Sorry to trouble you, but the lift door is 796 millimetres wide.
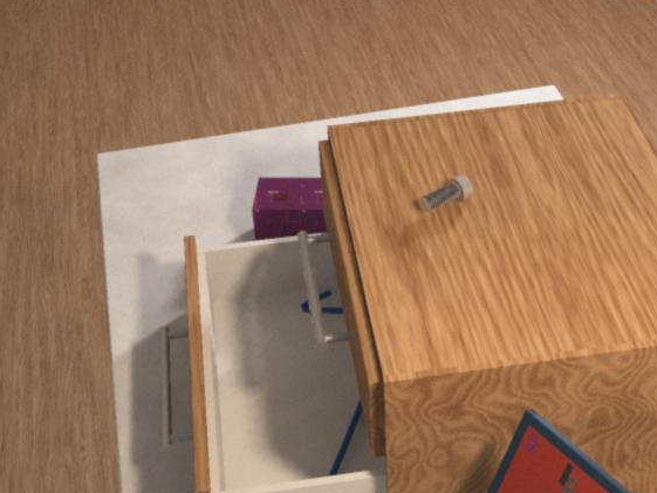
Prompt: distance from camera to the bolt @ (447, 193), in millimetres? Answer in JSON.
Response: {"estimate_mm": 1080}

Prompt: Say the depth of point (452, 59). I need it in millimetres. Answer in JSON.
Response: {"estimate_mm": 3196}

